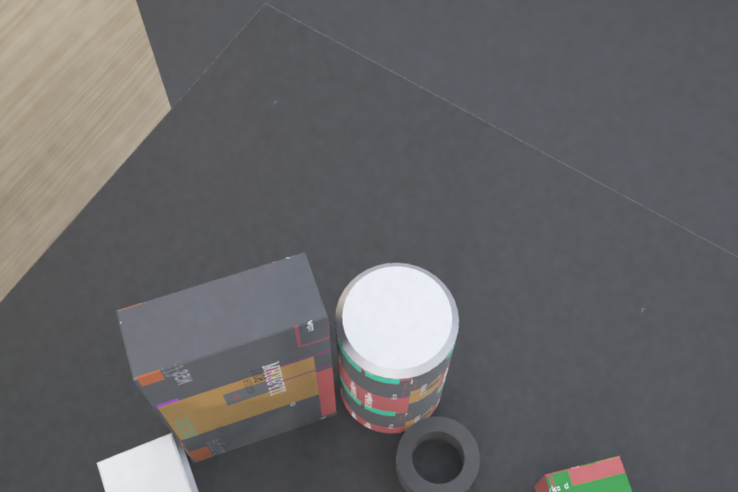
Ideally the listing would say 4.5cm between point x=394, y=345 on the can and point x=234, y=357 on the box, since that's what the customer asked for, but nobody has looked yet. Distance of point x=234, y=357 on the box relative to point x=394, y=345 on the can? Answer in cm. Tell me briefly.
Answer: Between point x=394, y=345 on the can and point x=234, y=357 on the box, the distance is 8.9 centimetres.
